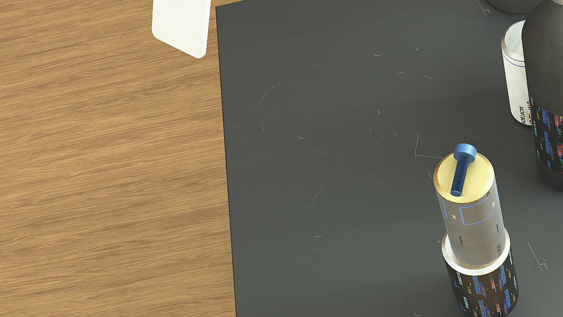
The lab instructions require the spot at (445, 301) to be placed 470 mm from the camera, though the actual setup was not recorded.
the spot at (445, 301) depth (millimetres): 1273
